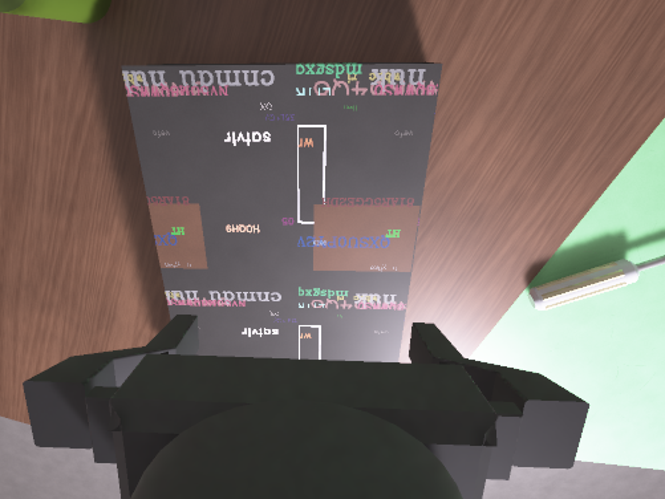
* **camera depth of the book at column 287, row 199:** 227 millimetres
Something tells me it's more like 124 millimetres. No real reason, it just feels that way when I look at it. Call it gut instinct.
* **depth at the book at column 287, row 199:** 227 millimetres
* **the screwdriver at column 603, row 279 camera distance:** 280 millimetres
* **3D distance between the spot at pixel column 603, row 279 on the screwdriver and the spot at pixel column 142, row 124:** 300 millimetres
